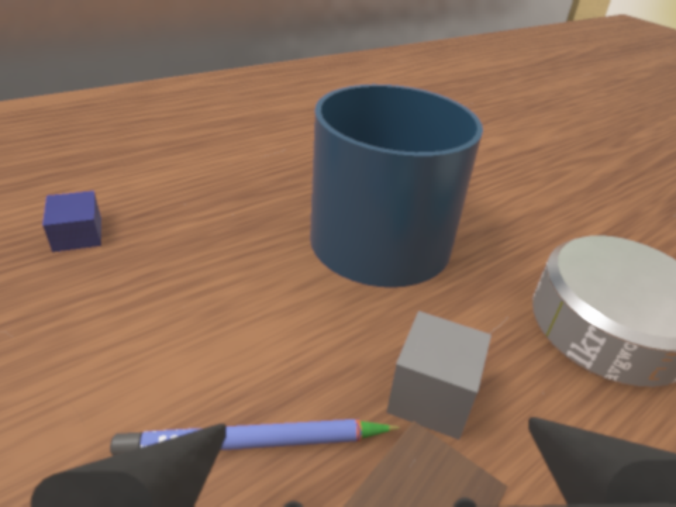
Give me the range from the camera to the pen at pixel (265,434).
0.204 meters.
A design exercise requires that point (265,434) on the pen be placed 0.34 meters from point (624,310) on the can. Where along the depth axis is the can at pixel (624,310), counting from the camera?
0.234 meters.
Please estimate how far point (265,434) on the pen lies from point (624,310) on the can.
0.172 meters.
